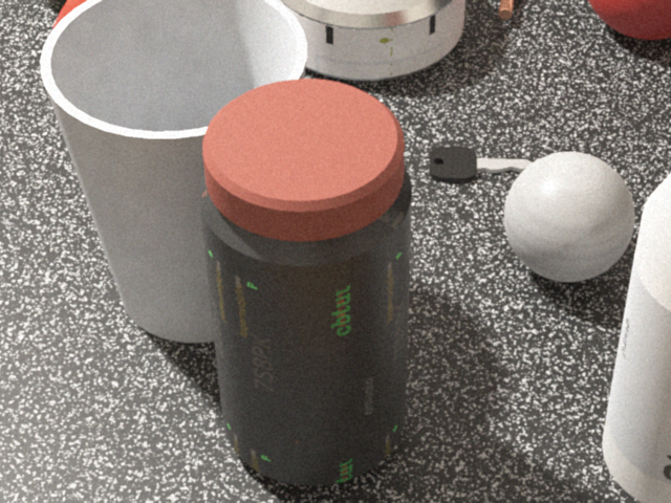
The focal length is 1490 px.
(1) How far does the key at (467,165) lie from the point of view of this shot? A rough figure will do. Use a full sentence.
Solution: The camera is separated from the key at (467,165) by 59 cm.
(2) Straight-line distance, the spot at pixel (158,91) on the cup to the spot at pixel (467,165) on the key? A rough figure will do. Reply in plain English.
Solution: Straight-line distance, the spot at pixel (158,91) on the cup to the spot at pixel (467,165) on the key: 13 cm.
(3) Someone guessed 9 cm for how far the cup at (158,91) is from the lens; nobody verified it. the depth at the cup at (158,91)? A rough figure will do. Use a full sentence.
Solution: Along the camera's viewing axis, the cup at (158,91) is 52 cm out.
